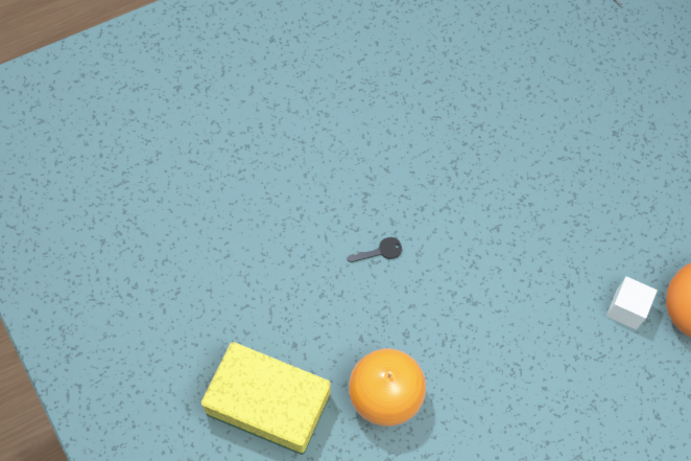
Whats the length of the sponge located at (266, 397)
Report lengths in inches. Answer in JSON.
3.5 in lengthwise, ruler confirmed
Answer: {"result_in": 3.5}
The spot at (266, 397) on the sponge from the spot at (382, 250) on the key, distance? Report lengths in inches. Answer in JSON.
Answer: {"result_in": 6.8}
